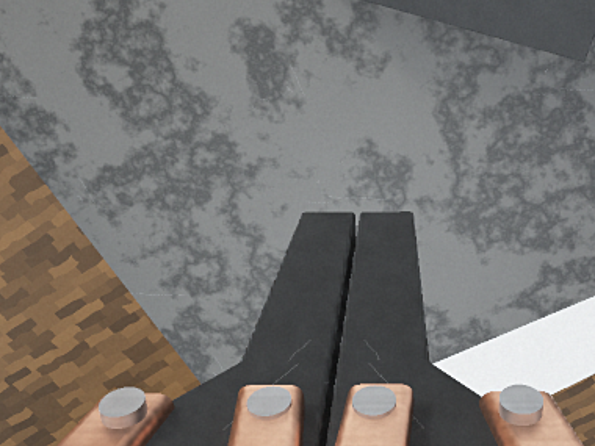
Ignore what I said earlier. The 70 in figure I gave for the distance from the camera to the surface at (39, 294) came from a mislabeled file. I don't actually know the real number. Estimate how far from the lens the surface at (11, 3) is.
Approximately 19.1 in.
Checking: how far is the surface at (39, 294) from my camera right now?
61.6 in or so.
